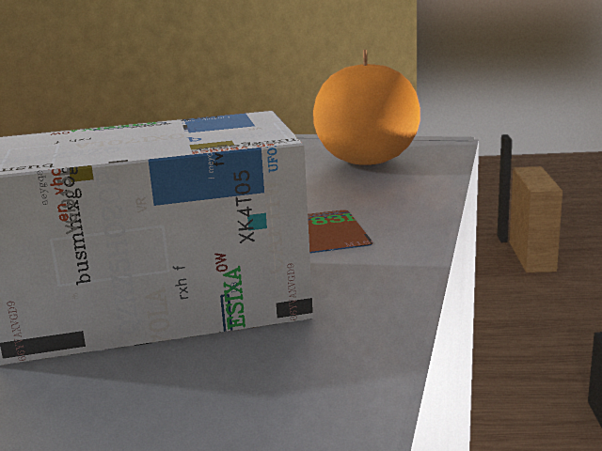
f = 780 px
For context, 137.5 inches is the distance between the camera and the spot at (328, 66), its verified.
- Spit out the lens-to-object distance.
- 137.5 inches
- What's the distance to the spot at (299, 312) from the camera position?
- 8.9 inches
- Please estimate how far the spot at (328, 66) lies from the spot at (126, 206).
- 132.7 inches
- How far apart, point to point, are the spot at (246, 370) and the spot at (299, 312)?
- 1.2 inches
